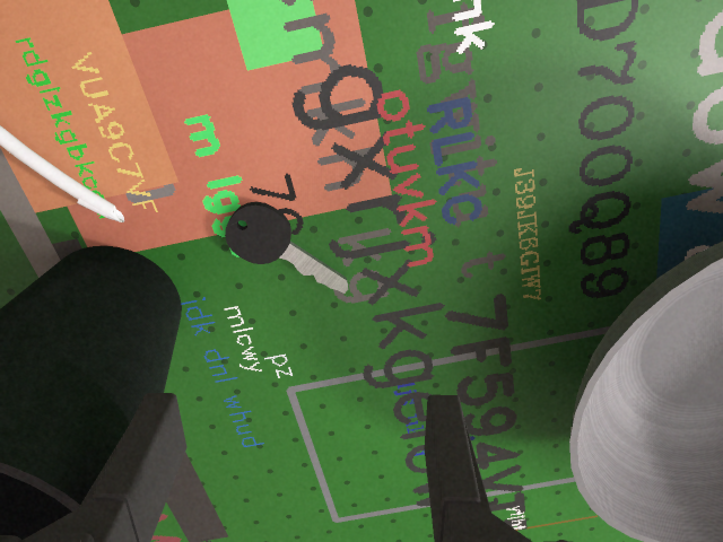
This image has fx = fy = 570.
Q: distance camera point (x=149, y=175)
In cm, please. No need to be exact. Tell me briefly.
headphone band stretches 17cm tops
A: Close to 21cm.
